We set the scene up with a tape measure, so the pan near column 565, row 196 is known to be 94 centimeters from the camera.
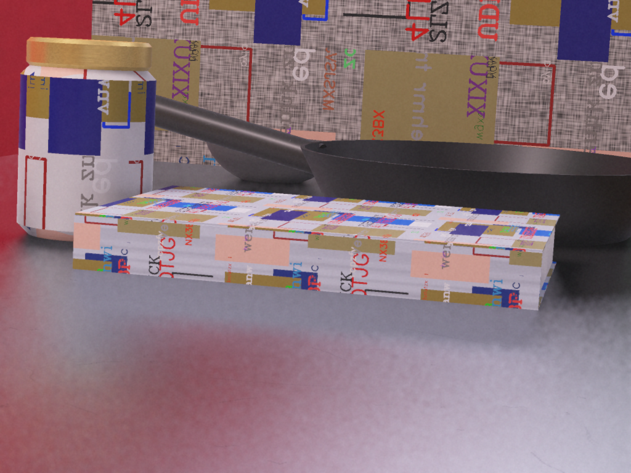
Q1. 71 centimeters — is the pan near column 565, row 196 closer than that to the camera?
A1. no

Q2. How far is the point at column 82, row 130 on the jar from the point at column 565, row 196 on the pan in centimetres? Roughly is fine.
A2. It comes to 31 centimeters.

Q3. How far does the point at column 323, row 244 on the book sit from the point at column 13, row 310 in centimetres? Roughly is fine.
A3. Straight line: 17 centimeters.

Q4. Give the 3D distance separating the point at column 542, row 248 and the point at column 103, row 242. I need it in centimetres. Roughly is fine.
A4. It comes to 23 centimeters.

